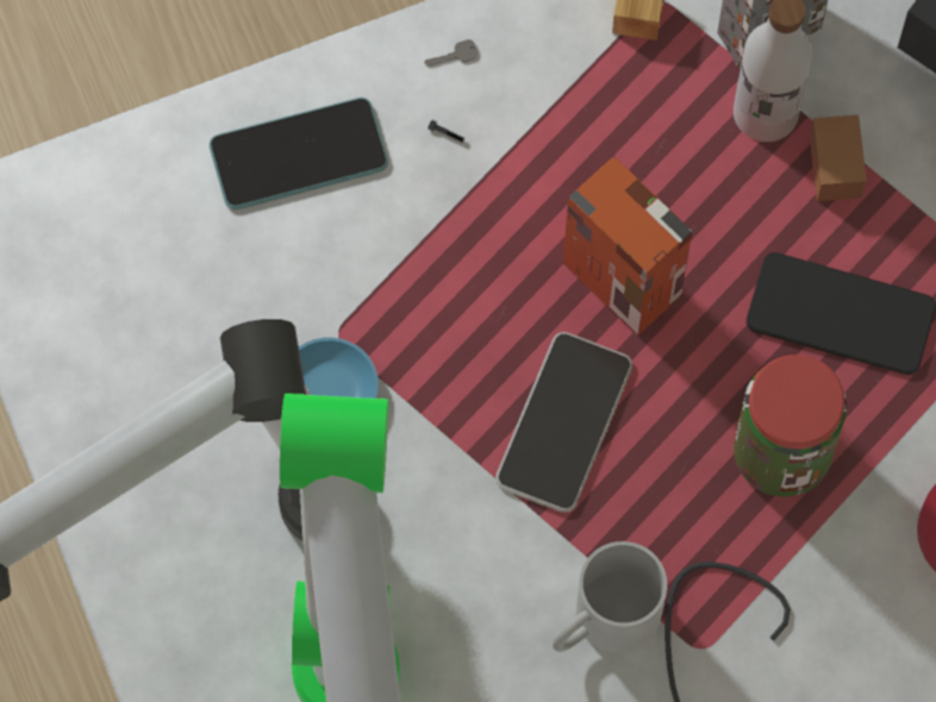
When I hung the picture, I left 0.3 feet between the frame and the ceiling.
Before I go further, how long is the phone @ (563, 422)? approximately 0.5 feet
